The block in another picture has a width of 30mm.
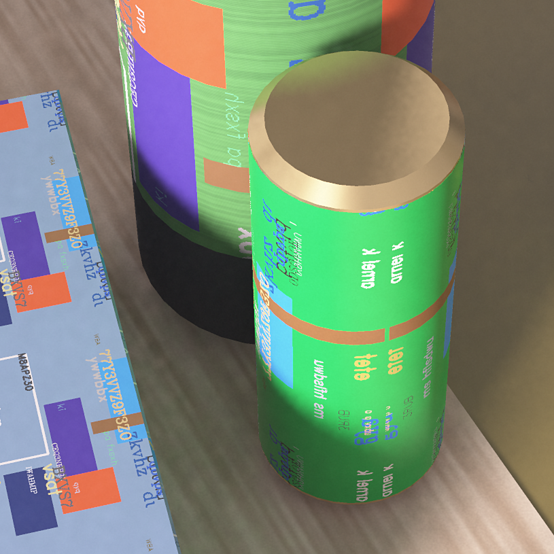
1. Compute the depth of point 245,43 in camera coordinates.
572mm.
